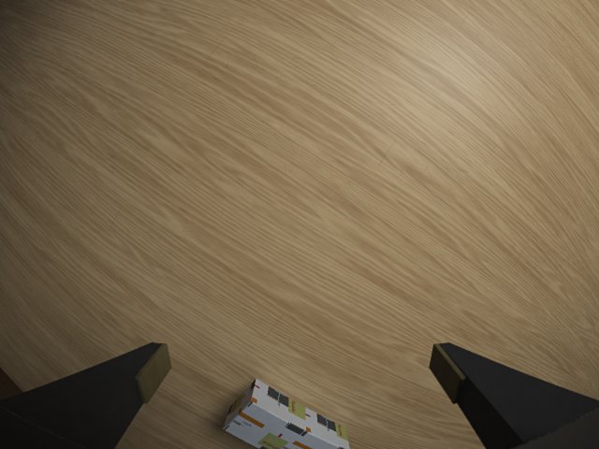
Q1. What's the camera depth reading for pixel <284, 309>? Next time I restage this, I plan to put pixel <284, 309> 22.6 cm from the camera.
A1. 22.1 cm

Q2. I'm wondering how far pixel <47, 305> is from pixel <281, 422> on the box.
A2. 24.7 cm

